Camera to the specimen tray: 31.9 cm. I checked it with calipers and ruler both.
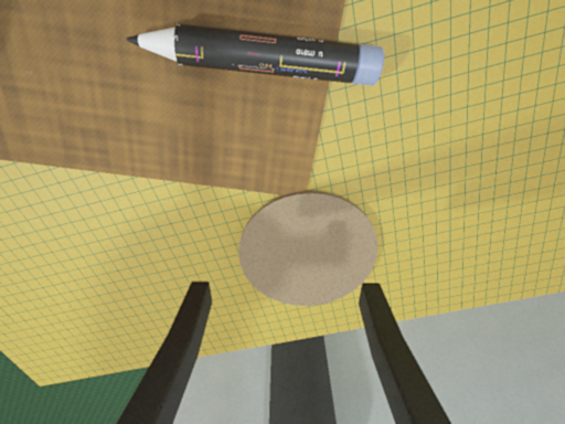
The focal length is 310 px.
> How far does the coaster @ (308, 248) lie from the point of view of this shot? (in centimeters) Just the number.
21.5
